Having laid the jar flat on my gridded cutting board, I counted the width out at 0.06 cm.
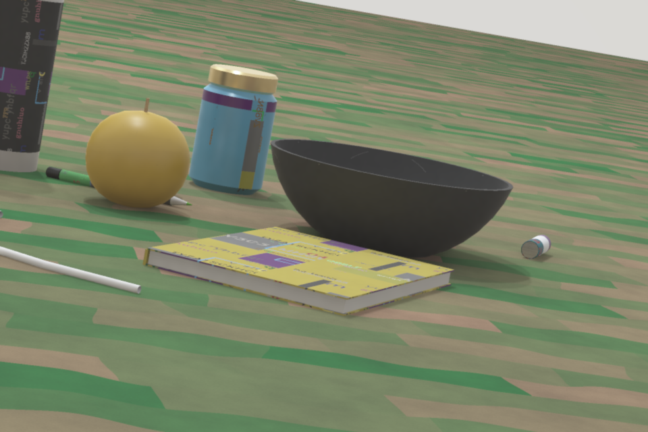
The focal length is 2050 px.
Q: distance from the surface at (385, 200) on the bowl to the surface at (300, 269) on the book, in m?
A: about 0.16 metres
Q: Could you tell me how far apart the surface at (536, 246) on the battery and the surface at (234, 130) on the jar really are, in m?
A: about 0.26 metres
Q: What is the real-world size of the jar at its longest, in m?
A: about 0.1 metres
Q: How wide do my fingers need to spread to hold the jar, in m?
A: Roughly 0.06 metres. The 0.06 cm figure must have the wrong number or unit.
